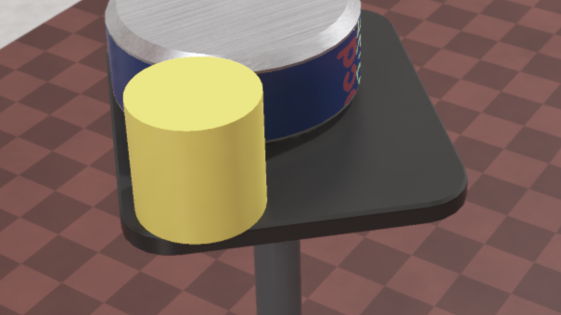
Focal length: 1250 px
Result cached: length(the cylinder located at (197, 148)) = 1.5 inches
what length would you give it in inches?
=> 1.5
